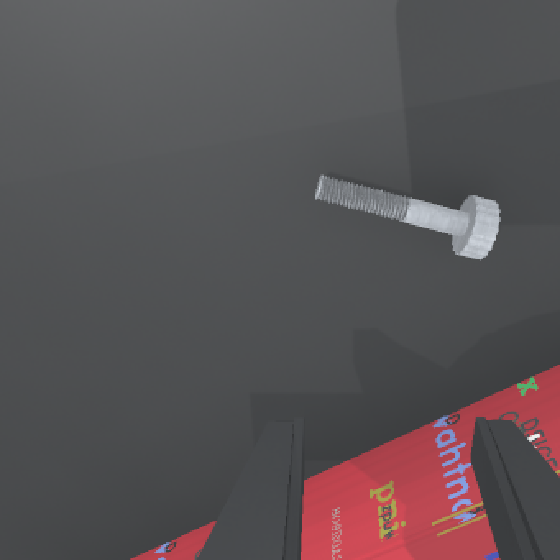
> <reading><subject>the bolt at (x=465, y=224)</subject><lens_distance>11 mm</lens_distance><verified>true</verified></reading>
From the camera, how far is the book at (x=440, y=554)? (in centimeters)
12.9 cm, roughly.
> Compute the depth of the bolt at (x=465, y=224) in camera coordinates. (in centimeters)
Roughly 11.3 cm. The 11 mm figure must have the wrong number or unit.
